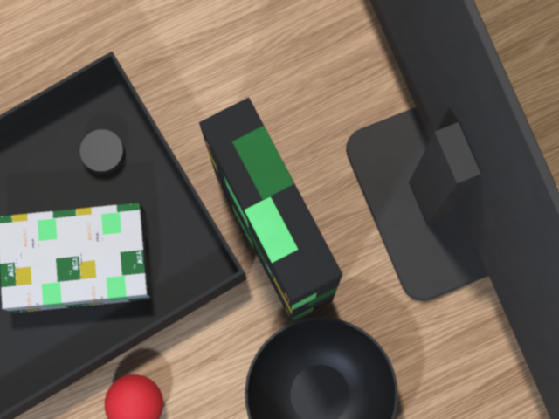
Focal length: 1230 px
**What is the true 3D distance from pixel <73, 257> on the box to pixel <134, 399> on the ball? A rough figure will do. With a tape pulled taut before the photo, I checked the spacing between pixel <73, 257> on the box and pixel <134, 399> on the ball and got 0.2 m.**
Between pixel <73, 257> on the box and pixel <134, 399> on the ball, the distance is 0.2 m.

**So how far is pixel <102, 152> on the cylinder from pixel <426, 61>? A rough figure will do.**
Measured in 3D, the distance from pixel <102, 152> on the cylinder to pixel <426, 61> is 0.5 m.

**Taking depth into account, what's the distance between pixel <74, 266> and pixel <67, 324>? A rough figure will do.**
From pixel <74, 266> to pixel <67, 324> it is 0.1 m.

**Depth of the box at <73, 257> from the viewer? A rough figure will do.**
The range from the camera to the box at <73, 257> is 1.6 m.

